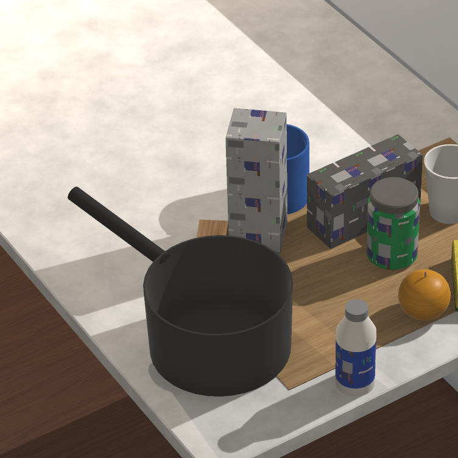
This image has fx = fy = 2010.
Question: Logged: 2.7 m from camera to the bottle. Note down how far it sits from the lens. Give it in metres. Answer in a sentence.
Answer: The depth of the bottle is 2.7 m.

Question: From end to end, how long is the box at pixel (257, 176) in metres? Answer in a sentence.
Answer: The span of the box at pixel (257, 176) along its longest direction is 0.2 m.

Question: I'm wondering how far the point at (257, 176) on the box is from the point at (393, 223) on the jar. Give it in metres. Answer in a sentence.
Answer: A straight line from the point at (393, 223) on the jar to the point at (257, 176) on the box would be 0.2 m long.

